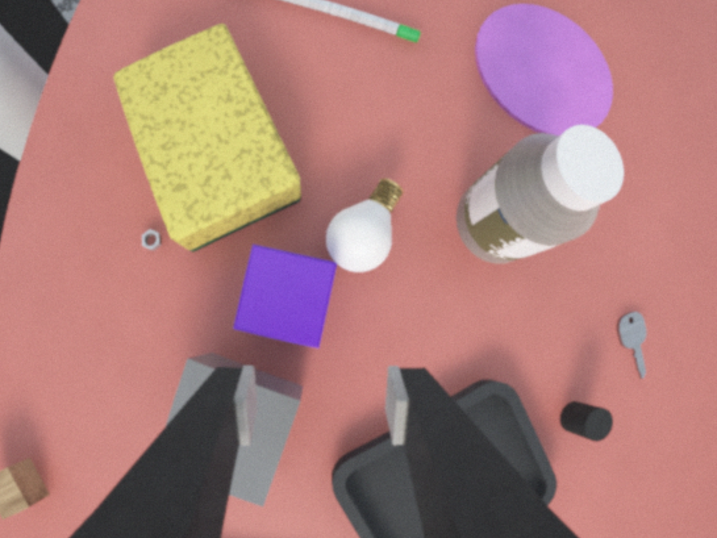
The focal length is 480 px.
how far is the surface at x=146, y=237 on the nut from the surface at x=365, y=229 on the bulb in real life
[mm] Estimated: 116 mm.
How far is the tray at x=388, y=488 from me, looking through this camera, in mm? Maybe 229 mm.
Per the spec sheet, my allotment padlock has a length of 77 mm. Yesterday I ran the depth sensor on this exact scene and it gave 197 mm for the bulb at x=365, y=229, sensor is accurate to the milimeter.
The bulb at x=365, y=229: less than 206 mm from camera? Yep.
